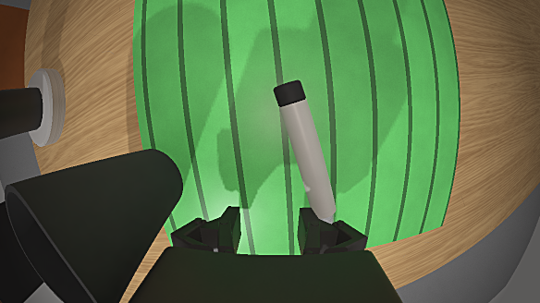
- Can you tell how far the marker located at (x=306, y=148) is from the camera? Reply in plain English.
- About 12 centimetres.
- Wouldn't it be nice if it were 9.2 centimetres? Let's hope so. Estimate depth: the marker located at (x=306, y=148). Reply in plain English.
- It's about 12 centimetres away.
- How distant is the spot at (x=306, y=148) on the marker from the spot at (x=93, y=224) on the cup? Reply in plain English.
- Somewhere around 11.4 centimetres.
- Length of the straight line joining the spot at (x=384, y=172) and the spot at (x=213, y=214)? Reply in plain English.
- The distance is about 13.9 centimetres.
